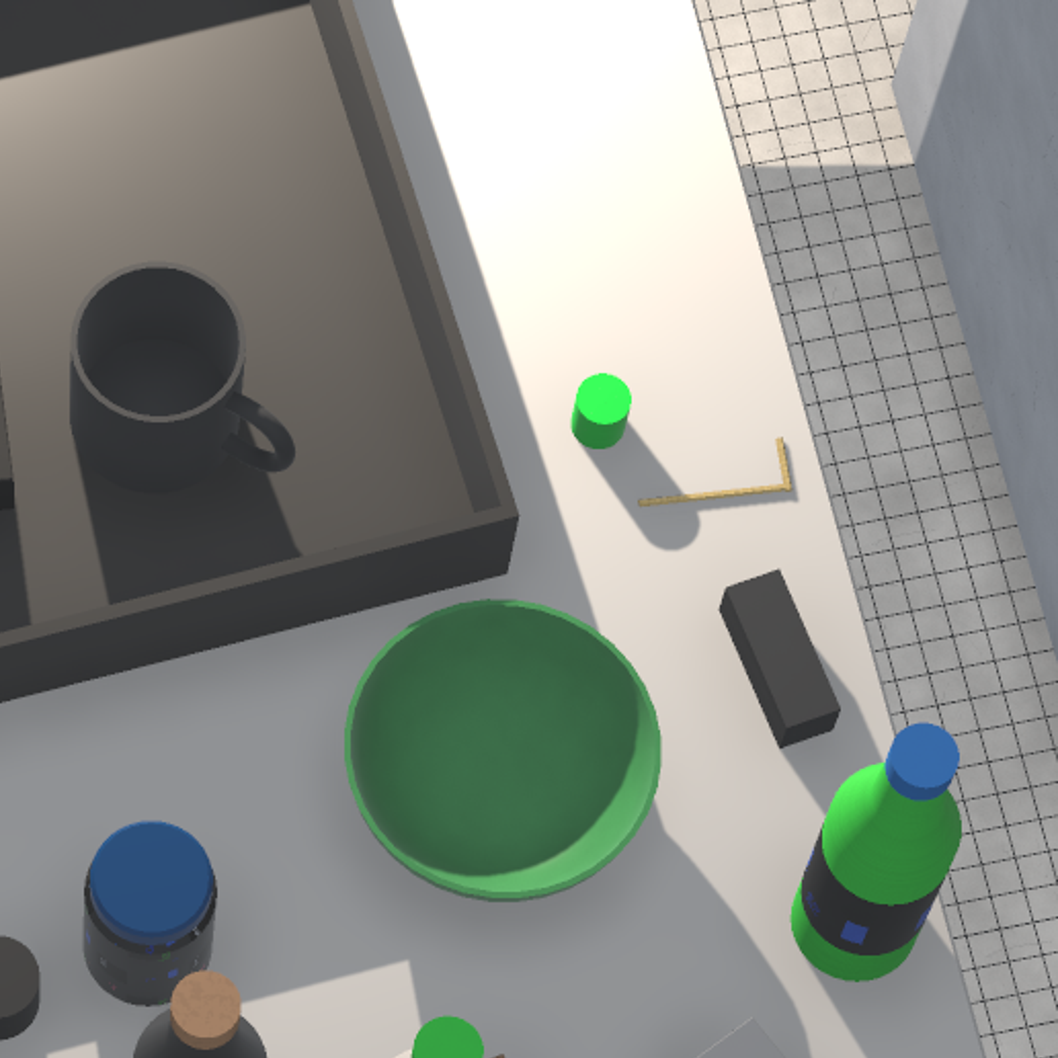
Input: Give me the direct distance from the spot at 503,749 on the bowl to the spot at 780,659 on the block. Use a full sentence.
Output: Measured point to point, the spot at 503,749 on the bowl and the spot at 780,659 on the block are 14 cm apart.
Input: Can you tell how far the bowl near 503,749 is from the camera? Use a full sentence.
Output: Relative to the camera, the bowl near 503,749 sits at a depth of 275 cm.
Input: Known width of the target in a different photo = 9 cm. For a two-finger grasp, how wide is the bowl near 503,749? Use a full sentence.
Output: The bowl near 503,749 measures 15 cm across.
